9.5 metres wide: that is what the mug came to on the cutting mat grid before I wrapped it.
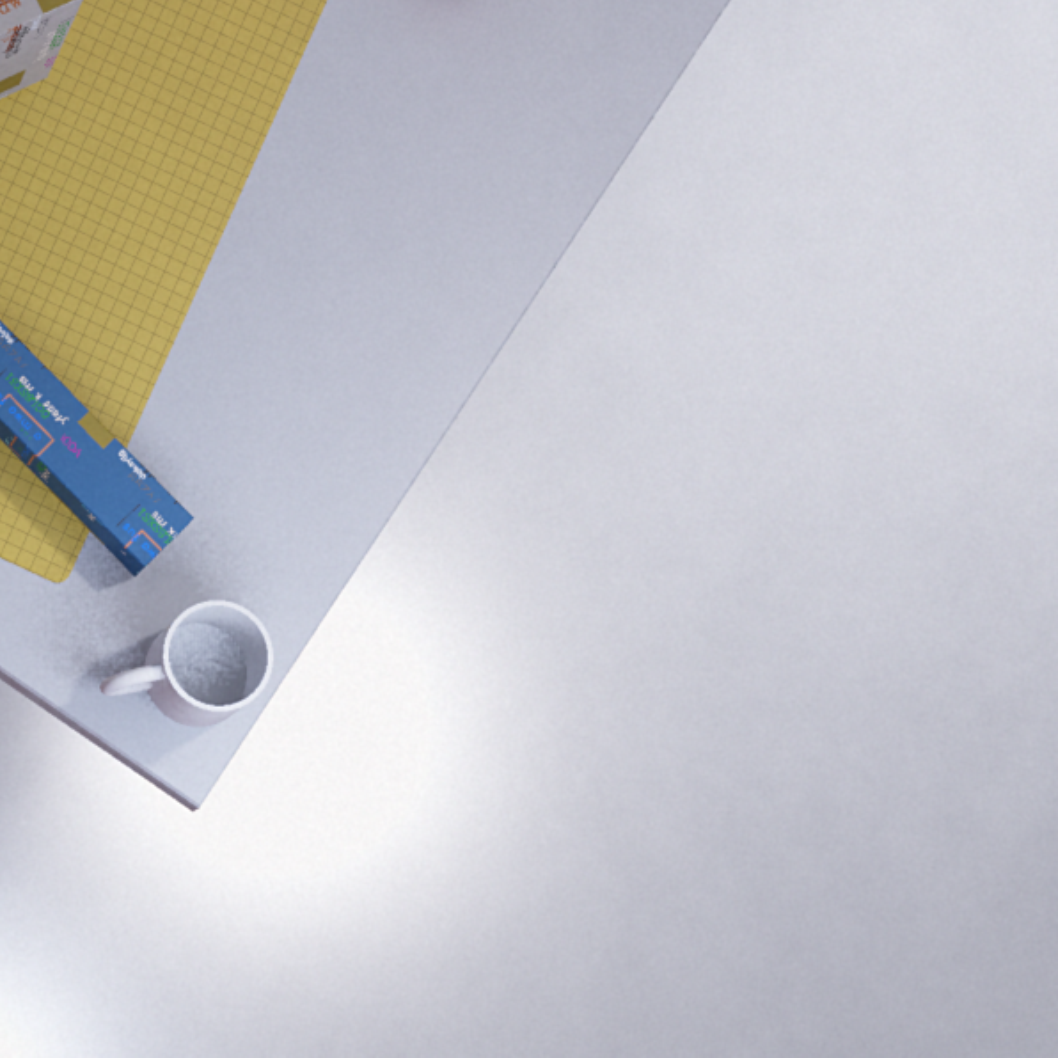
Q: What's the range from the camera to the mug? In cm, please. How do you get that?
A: 9.5 metres can't be right, so I'll go by the picture.
Real size: about 8.4 cm
Endpoints: (156, 708), (258, 621)
Apparent size = sqrt((258 - 156)^2 + (708 - 621)^2) = 134 px
Focal length: about 3830 px
Distance from the camera = focal length * real size / apparent size = 3830 * 8.4 / 134 = 240.1 cm
